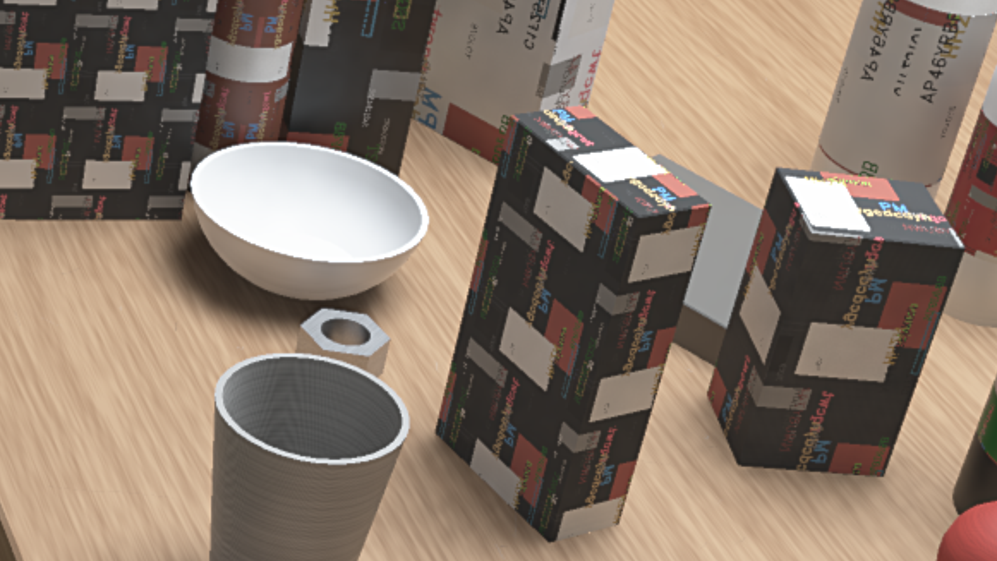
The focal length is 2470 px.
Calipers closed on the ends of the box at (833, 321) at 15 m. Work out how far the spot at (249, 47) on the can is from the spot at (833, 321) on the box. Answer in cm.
approximately 33.6 cm
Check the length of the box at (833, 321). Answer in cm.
It looks closer to 14.8 cm, so I'd double-check that 15 m.
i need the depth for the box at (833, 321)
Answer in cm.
approximately 117.2 cm
